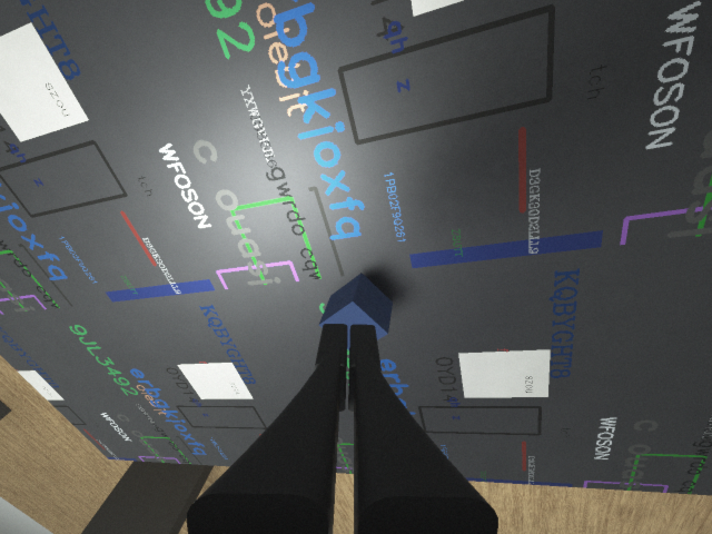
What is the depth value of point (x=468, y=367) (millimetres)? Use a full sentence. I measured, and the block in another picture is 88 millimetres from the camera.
Point (x=468, y=367) is at a depth of 264 millimetres.

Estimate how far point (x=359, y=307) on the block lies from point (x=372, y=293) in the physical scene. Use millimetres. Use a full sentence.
The direct distance between point (x=359, y=307) on the block and point (x=372, y=293) works out to 23 millimetres.

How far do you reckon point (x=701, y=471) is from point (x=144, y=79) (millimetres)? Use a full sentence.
The distance from point (x=701, y=471) to point (x=144, y=79) is 494 millimetres.

